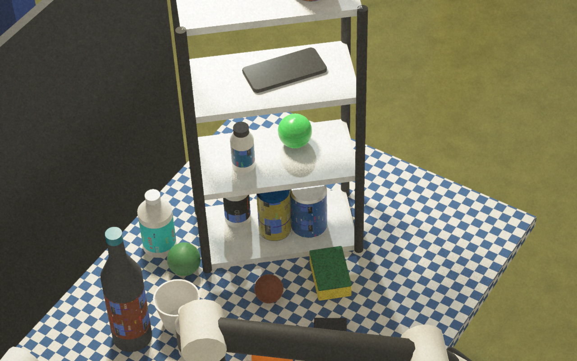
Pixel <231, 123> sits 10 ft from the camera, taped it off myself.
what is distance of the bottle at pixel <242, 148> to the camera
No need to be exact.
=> 8 ft
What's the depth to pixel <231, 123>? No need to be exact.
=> 10 ft
